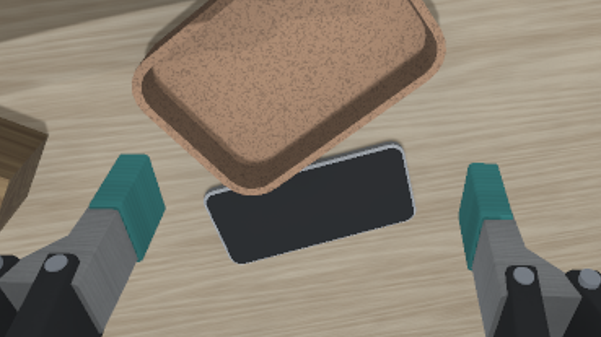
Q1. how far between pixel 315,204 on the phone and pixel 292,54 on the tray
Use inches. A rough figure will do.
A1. The distance is about 5 inches.

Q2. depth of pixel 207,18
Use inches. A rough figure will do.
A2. Depth: 11 inches.

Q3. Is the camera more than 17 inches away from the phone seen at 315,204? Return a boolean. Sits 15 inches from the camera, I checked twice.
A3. False

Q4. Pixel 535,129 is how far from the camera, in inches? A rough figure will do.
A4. The camera is 14 inches from pixel 535,129.

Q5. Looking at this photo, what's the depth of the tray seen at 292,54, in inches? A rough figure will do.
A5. The depth is 13 inches.

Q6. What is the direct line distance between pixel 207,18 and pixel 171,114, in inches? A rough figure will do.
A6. 3 inches

